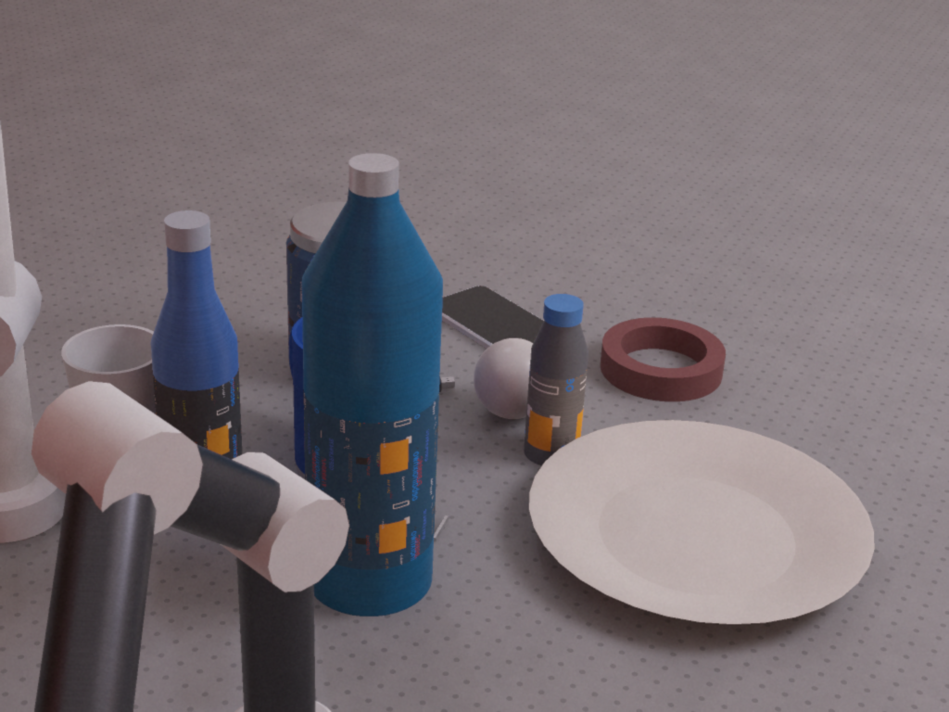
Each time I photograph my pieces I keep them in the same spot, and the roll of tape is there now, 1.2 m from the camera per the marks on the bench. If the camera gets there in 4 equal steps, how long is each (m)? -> 0.3 m
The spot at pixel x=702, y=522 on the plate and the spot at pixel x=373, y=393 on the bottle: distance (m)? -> 0.31 m
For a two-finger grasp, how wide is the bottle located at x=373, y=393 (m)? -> 0.083 m
